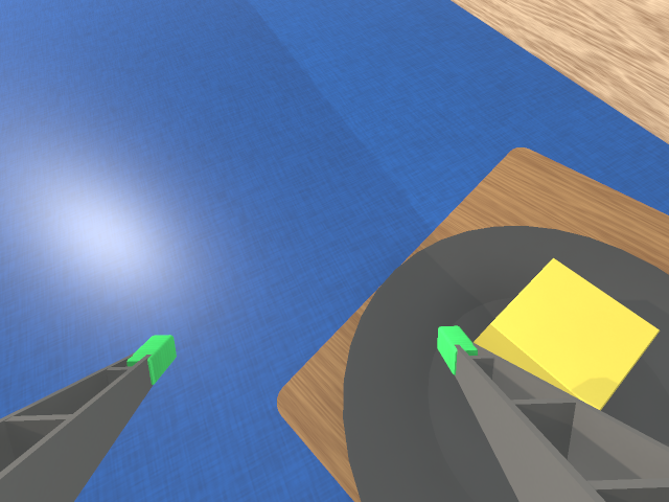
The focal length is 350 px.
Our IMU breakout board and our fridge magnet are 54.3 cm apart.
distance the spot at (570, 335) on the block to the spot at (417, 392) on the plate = 8.6 cm.
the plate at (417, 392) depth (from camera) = 20.2 cm.
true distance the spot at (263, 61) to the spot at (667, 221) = 41 cm.
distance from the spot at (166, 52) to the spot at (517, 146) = 42.2 cm.
